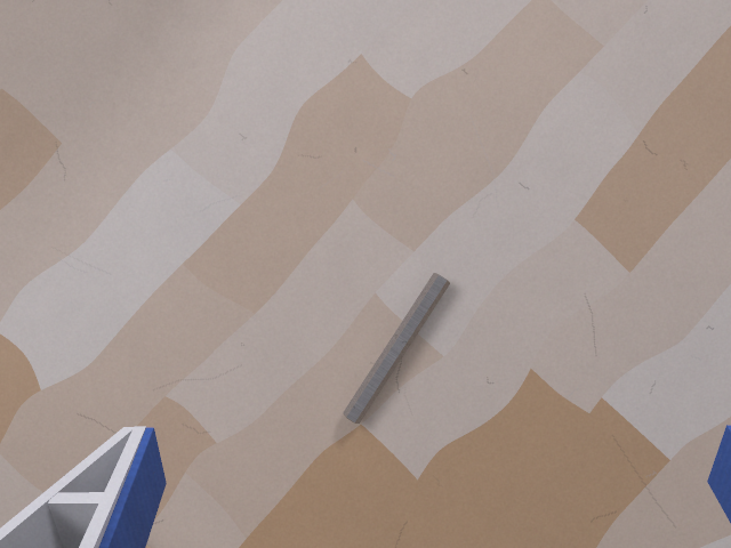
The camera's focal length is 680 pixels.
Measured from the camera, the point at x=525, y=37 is 21 centimetres away.
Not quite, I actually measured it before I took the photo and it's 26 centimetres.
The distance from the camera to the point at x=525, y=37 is 26 centimetres.
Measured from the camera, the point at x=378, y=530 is 25.9 centimetres away.
